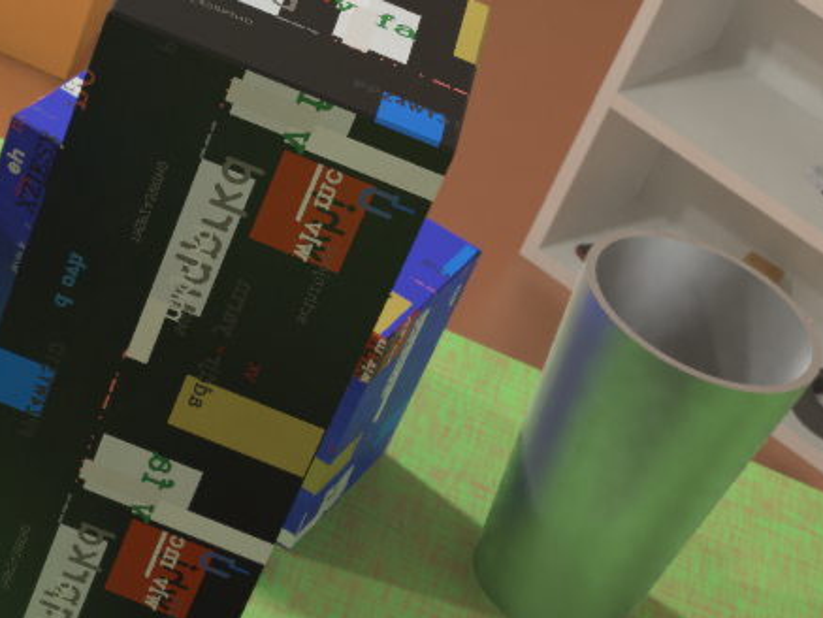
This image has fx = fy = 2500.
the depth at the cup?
677mm
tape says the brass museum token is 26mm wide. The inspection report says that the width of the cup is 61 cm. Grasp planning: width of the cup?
It looks closer to 61mm, so I'd double-check that 61 cm.
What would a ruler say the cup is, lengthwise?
120mm
